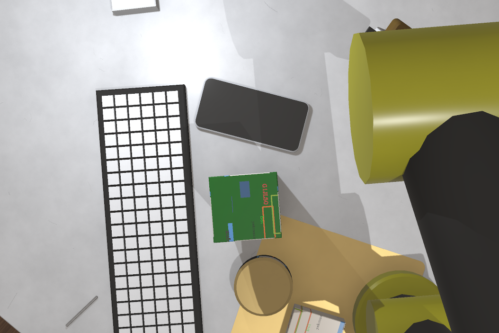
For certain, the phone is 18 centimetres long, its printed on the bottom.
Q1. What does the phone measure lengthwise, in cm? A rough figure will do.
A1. 18 centimetres

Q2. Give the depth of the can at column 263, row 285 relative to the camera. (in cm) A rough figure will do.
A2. 88 centimetres

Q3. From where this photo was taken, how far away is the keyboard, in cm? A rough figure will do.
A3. 90 centimetres

